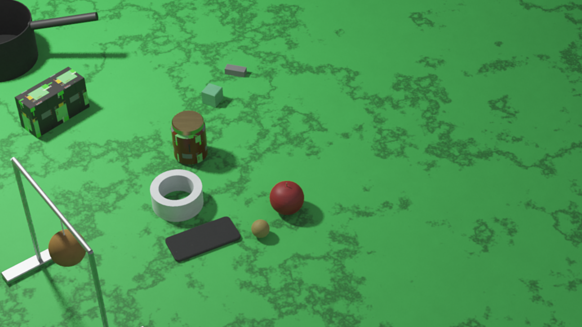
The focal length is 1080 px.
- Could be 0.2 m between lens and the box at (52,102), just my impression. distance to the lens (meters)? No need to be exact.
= 2.5
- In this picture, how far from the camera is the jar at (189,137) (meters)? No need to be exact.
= 2.4
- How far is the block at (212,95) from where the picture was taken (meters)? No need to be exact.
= 2.6
